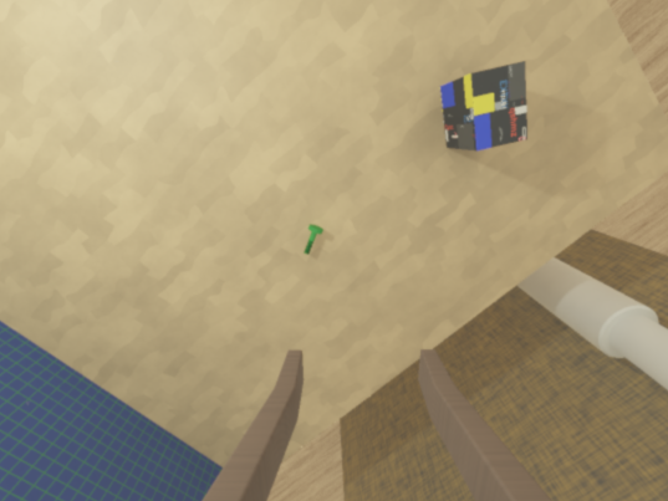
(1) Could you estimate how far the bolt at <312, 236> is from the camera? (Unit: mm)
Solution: approx. 417 millimeters
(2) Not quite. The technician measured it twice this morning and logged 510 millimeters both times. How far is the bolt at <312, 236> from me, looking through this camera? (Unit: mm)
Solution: 510 millimeters
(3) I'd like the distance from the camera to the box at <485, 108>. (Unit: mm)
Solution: approx. 371 millimeters
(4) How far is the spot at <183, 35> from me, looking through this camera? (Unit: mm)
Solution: approx. 432 millimeters
